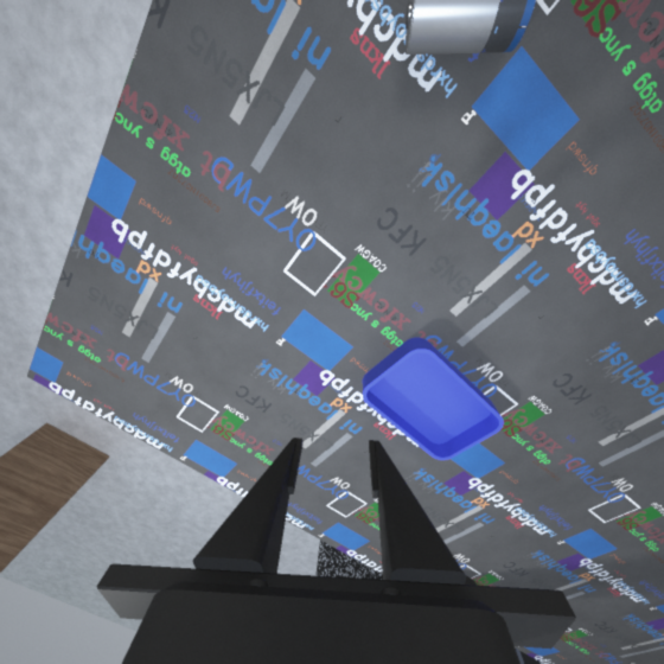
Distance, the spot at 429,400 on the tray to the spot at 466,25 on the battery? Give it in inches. Approx. 8.8 inches.
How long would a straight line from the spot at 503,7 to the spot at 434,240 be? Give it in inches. Approx. 4 inches.
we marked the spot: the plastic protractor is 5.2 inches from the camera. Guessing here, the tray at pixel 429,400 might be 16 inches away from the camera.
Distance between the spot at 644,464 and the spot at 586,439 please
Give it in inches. Approx. 2.5 inches.
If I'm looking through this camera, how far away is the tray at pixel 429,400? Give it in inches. Approx. 9.4 inches.
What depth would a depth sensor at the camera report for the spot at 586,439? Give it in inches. Approx. 9.7 inches.
